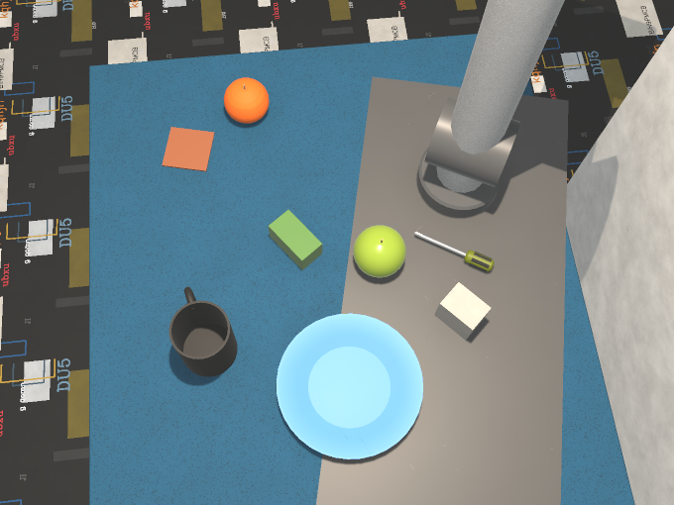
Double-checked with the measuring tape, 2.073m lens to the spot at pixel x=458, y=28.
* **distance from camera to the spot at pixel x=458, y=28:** 2.073m
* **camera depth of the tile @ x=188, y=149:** 1.038m
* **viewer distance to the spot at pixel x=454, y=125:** 0.883m
